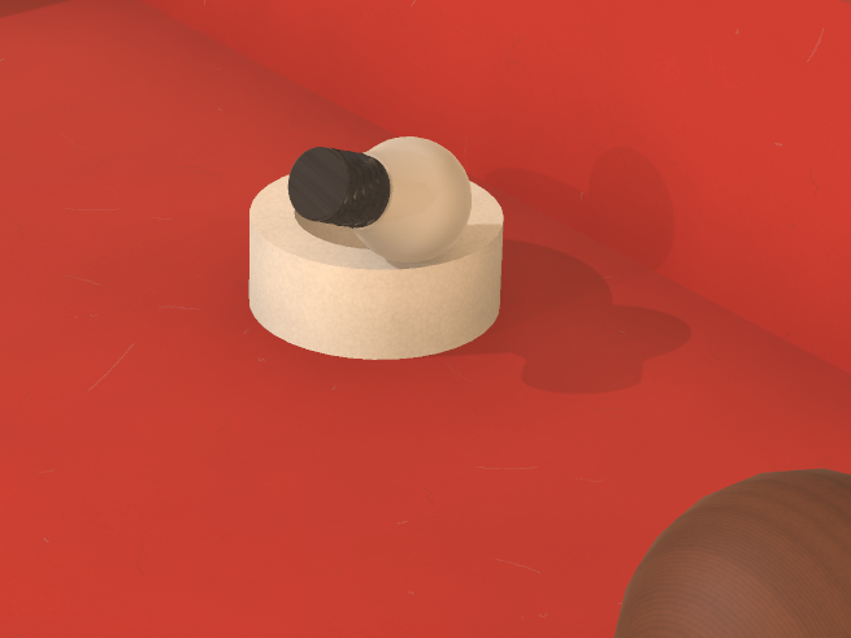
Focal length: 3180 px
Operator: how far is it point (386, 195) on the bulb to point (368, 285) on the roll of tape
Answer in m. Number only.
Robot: 0.025
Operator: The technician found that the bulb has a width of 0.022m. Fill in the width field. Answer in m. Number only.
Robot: 0.022
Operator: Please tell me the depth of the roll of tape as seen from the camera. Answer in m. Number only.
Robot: 0.606
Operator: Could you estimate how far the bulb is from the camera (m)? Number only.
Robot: 0.588
